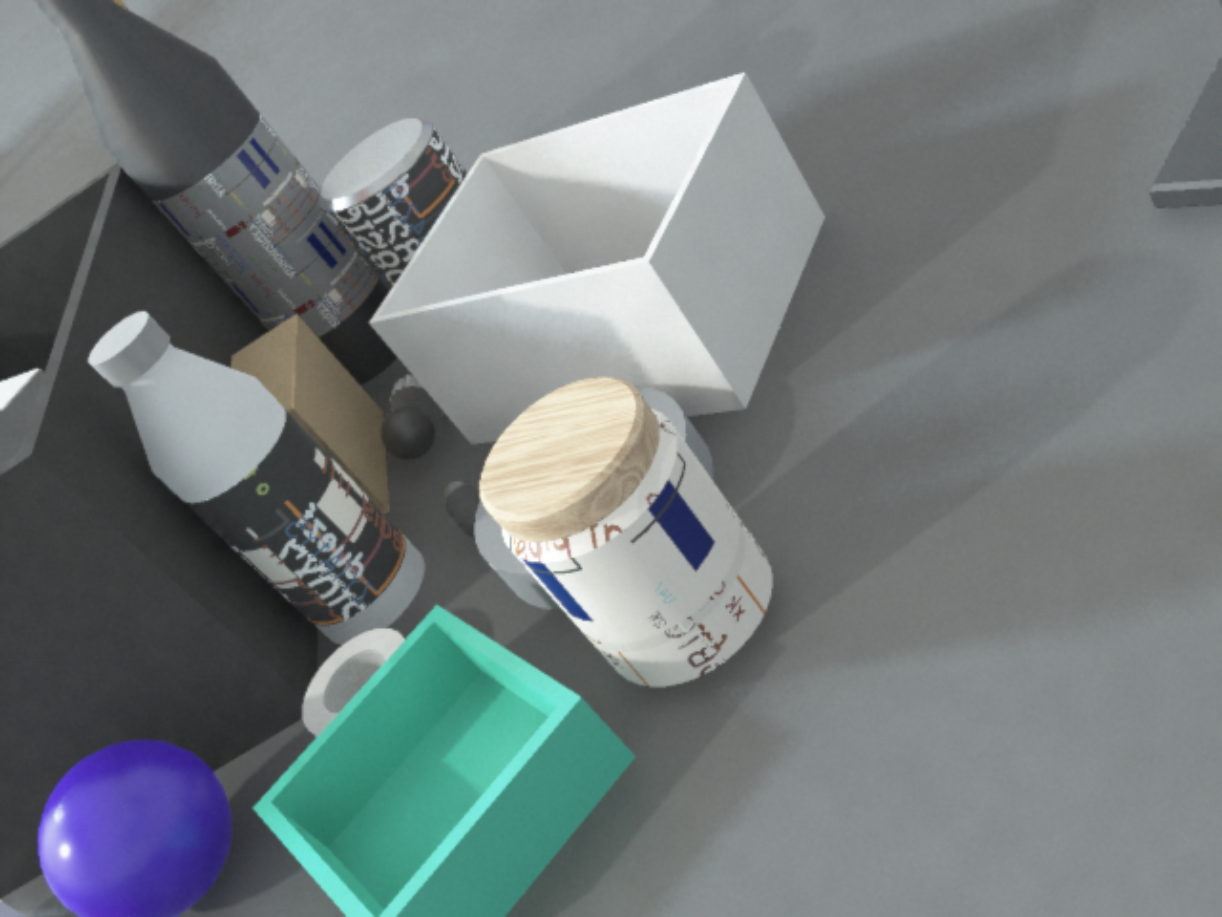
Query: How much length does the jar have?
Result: 11.2 centimeters.
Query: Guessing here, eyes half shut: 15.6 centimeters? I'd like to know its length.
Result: It's about 11.2 centimeters long.
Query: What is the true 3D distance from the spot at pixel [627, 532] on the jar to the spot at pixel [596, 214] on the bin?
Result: I'd say 30.7 centimeters.
